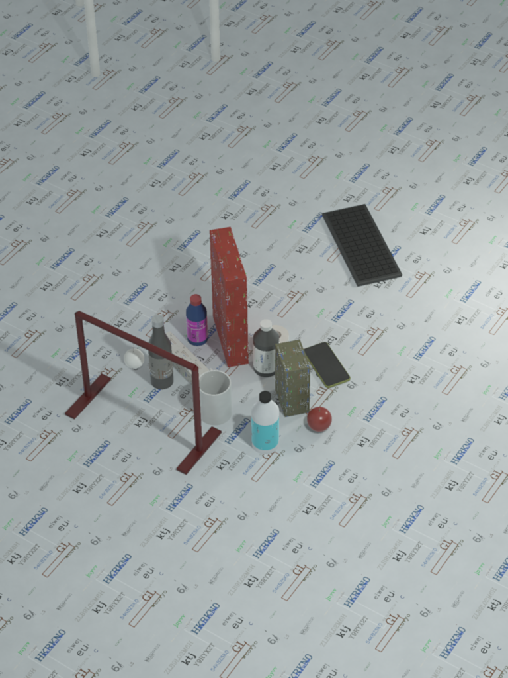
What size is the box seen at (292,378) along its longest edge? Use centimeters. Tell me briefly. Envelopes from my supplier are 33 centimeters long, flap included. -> Around 20 centimeters, longest side.
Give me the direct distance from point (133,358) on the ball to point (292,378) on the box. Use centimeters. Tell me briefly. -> Approximately 40 centimeters.
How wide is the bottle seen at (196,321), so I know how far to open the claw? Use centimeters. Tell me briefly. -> About 5 centimeters.
